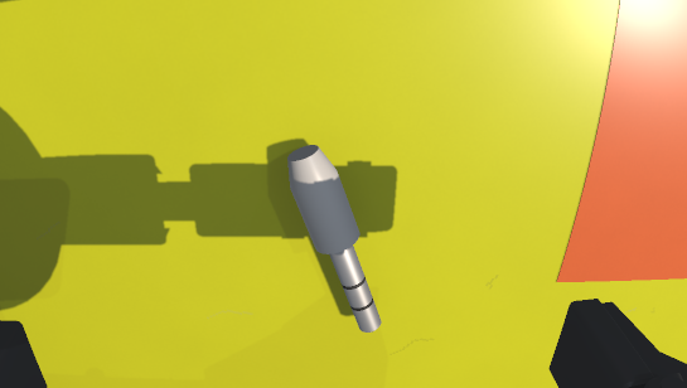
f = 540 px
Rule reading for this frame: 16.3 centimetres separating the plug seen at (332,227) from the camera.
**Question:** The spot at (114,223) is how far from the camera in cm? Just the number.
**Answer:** 17.5

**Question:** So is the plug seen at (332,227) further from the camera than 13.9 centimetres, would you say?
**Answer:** Yep

